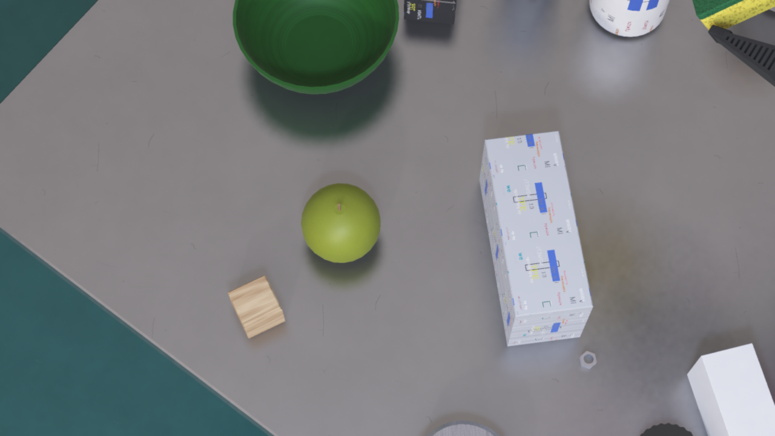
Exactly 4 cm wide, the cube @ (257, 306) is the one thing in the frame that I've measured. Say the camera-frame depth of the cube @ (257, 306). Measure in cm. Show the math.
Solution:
True size ≈ 4.0 cm, as given
Opposite edges: (237, 315), (275, 297)
Apparent size = sqrt((275 - 237)^2 + (315 - 297)^2) = 42 px
Focal length ≈ 1360 px
Distance from the camera = focal length * true size / apparent size = 1360 * 4.0 / 42 = 129.5 cm
